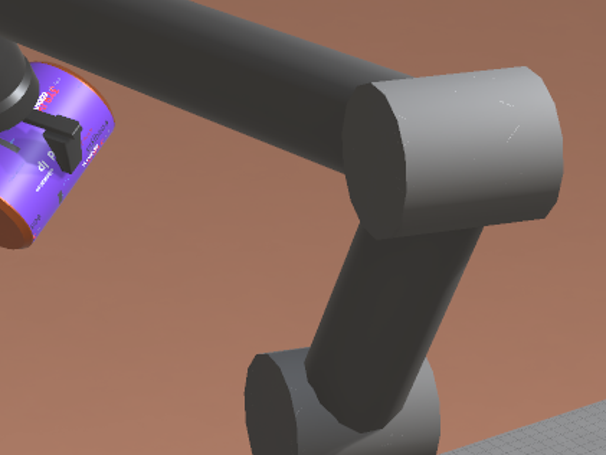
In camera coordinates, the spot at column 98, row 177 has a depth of 15.2 feet.
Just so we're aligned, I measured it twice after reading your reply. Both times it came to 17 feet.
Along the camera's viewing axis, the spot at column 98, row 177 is 17 feet out.
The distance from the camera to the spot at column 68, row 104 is 7.4 feet.
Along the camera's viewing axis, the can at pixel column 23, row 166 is 7.3 feet out.
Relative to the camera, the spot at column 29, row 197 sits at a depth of 7.3 feet.
